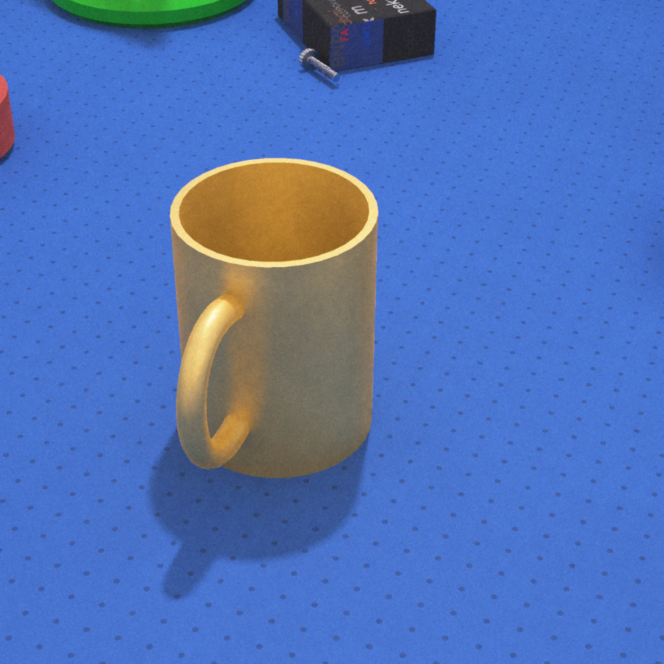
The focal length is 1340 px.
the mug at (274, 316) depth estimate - 17.8 inches
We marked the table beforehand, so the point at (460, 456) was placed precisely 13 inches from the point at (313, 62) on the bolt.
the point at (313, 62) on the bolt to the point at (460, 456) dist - 13 inches
